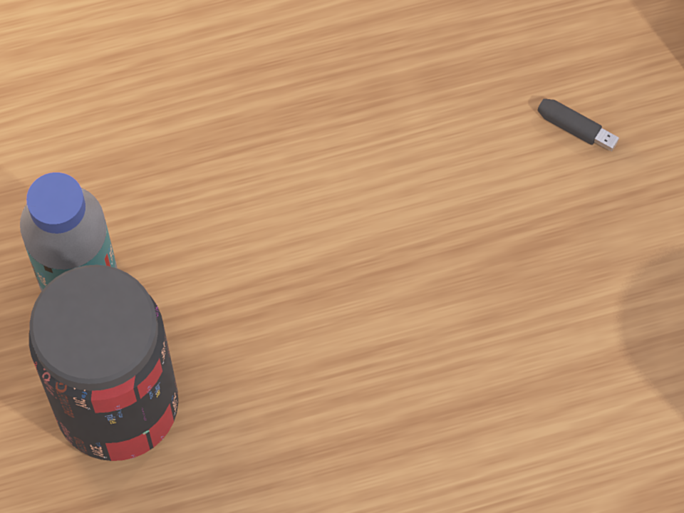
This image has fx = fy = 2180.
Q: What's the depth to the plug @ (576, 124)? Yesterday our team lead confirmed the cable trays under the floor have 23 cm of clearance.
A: Approx. 127.8 cm
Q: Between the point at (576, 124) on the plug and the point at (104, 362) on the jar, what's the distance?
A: Approx. 34.3 cm
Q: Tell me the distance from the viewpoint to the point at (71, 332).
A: Approx. 109.9 cm
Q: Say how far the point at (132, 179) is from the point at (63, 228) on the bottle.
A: Approx. 13 cm
